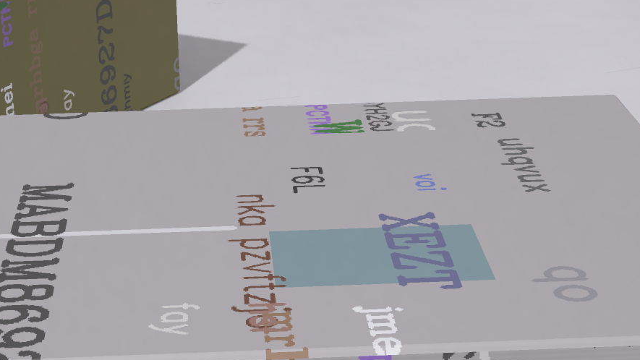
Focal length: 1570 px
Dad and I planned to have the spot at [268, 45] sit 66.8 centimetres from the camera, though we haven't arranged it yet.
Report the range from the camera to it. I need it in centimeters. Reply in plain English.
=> The range from the camera to the spot at [268, 45] is 52.4 centimetres.
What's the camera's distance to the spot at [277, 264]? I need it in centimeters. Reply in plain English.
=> The camera sees the spot at [277, 264] at a depth of 19.3 centimetres.
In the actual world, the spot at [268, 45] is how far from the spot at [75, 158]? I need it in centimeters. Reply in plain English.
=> In the real scene, the spot at [268, 45] and the spot at [75, 158] are separated by 29.7 centimetres, point to point.
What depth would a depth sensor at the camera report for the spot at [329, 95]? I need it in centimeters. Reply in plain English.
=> The z-distance from the camera to the spot at [329, 95] is 47.1 centimetres.
